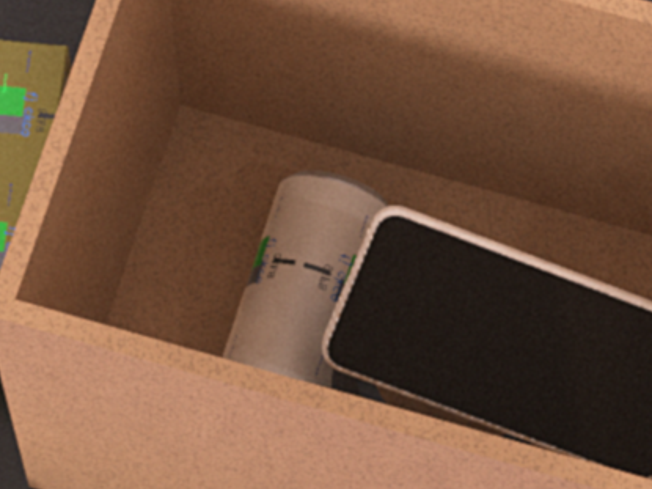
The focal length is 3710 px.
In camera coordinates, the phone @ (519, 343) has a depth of 1.53 meters.
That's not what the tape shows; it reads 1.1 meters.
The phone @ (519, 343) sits 1.1 meters from the camera.
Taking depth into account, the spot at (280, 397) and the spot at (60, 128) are 0.1 meters apart.
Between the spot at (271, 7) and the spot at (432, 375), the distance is 0.12 meters.
